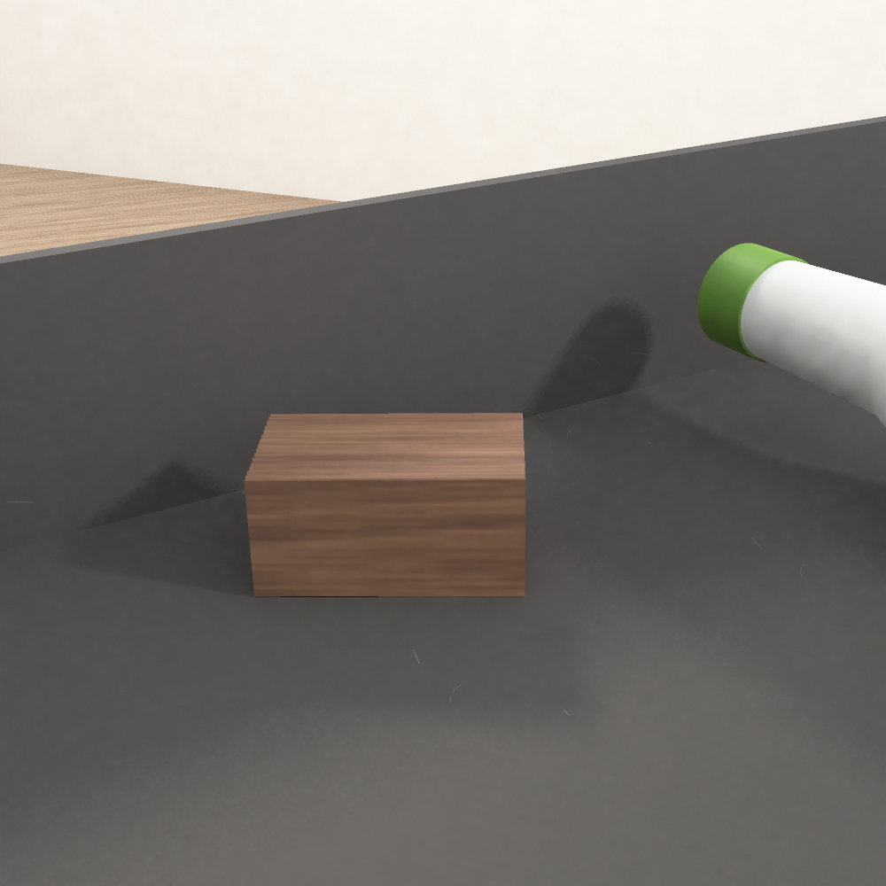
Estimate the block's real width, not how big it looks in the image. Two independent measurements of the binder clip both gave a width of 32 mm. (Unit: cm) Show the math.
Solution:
Distance ≈ 30.5 cm
Endpoints: (246, 505), (524, 505)
Size in the image = 524 − 246 = 278 px
Focal length ≈ 1370 px
Physical size = distance × size in the image / focal length = 30.5 × 278 / 1370 = 6.2 cm
